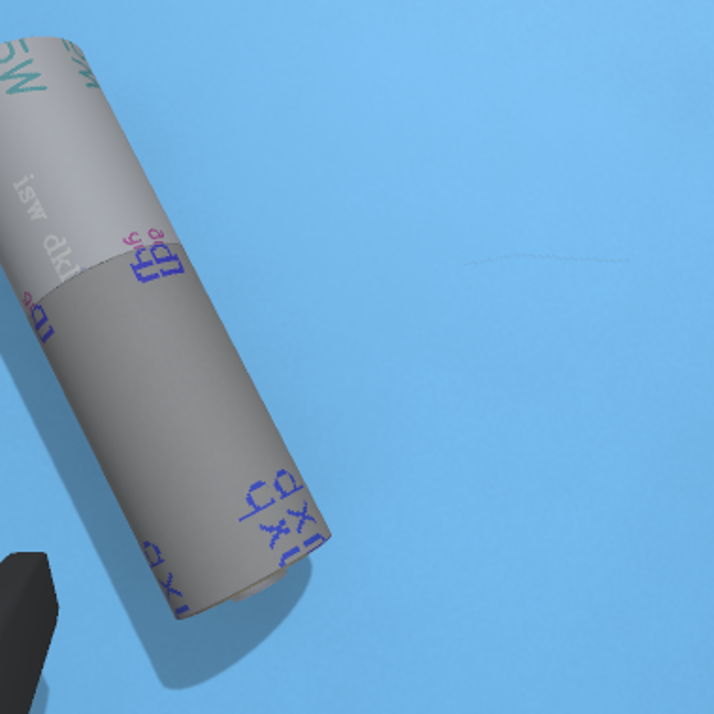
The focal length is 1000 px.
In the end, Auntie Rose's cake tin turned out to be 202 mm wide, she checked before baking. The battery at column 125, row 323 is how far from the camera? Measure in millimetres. 113mm
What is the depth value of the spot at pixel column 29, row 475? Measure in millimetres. 132mm
